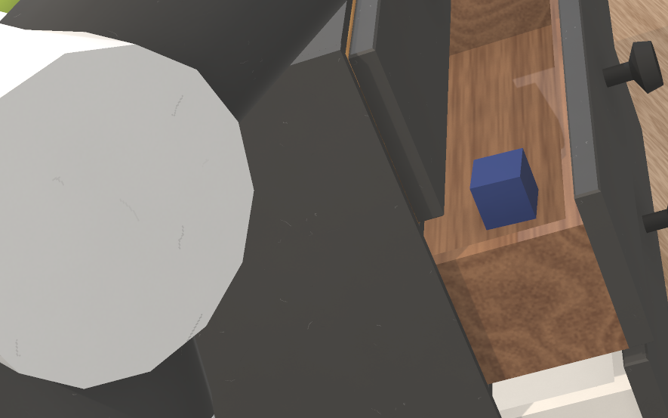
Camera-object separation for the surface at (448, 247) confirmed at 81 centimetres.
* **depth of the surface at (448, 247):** 81 centimetres.
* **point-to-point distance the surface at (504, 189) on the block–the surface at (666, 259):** 28 centimetres.
